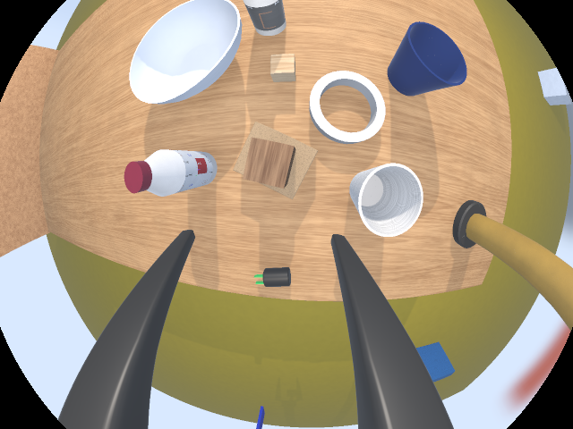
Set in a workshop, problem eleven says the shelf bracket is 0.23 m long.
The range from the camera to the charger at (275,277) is 0.27 m.
